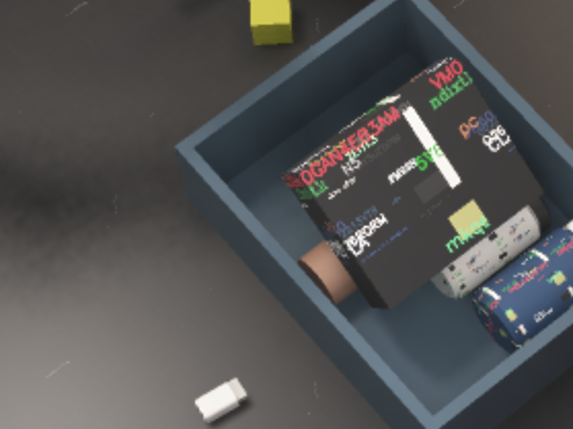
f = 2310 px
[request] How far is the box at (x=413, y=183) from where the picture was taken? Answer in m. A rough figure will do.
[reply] ~2.2 meters
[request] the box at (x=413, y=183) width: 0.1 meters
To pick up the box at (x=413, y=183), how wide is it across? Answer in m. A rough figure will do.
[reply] 0.1 meters
